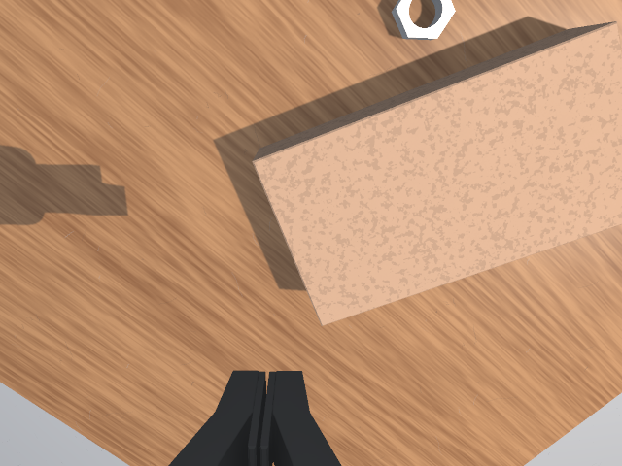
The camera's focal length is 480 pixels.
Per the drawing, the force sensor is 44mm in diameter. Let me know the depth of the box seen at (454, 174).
around 232mm
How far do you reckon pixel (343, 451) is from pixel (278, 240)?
around 167mm
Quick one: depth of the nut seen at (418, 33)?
around 239mm
